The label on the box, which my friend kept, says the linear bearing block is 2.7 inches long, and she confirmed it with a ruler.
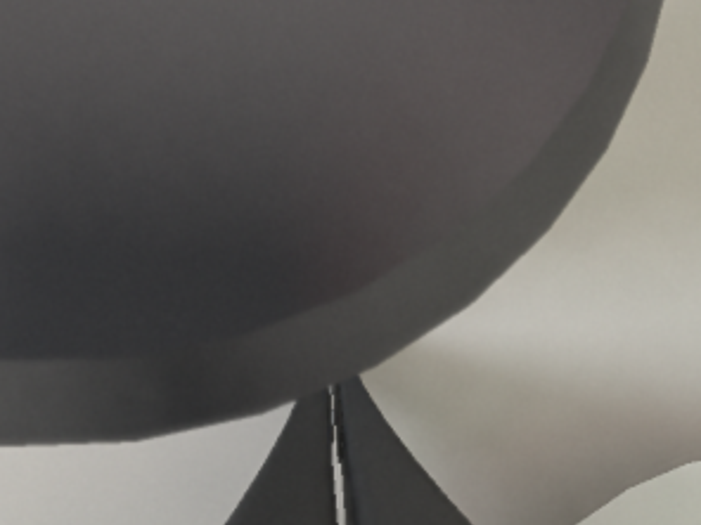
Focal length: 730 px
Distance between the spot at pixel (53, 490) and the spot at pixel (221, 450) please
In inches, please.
~1.3 inches
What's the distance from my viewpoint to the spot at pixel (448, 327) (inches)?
~6.4 inches
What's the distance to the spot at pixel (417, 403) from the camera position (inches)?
~6.3 inches
